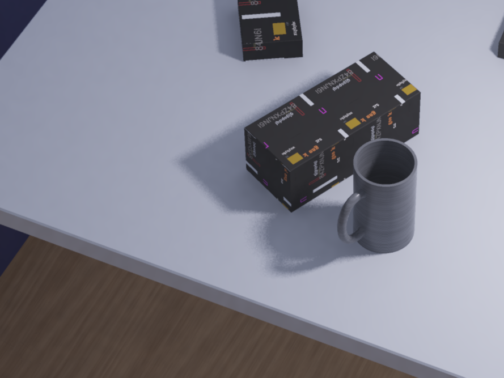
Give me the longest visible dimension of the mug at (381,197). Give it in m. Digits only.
0.13
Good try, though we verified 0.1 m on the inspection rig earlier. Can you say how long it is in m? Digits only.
0.1
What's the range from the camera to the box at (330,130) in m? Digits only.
1.74
